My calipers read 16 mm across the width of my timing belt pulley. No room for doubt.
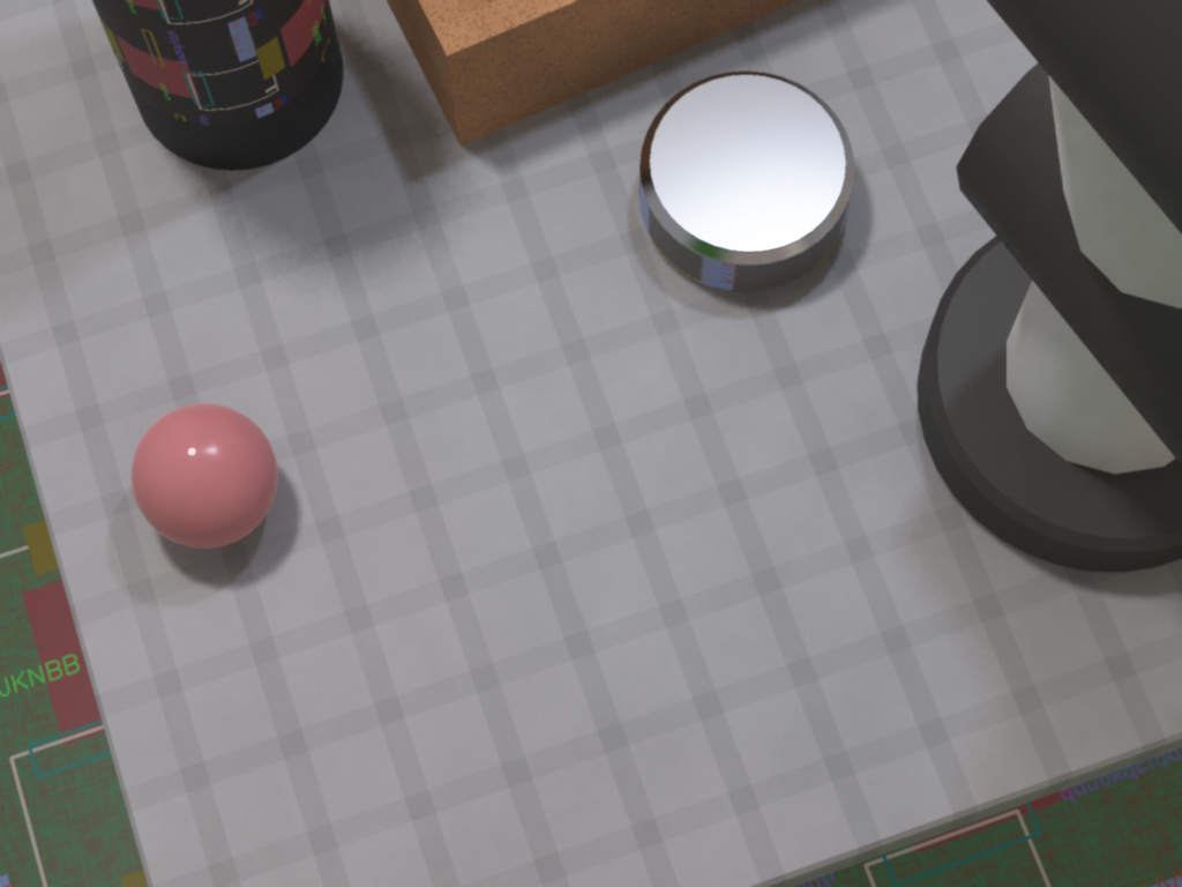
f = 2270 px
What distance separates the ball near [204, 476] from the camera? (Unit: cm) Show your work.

Actual size ≈ 5.4 cm
Opposite edges: (152, 527), (255, 424)
Size in pixels = √((255 − 152)² + (527 − 424)²) = 146 px
Depth = focal length × actual size / size in pixels = 2270 × 5.4 / 146 = 84.0 cm
